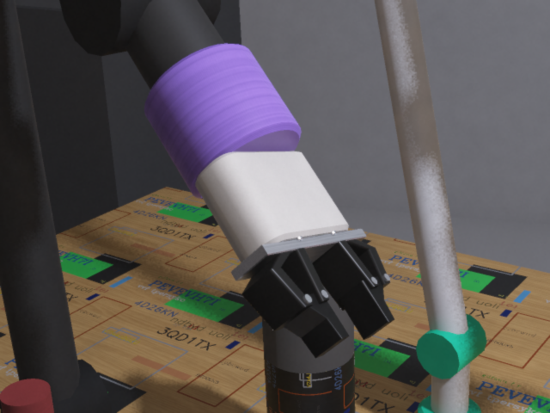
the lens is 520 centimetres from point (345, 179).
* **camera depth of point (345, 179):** 520 centimetres
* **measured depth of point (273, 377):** 113 centimetres
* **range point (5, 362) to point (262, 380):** 47 centimetres
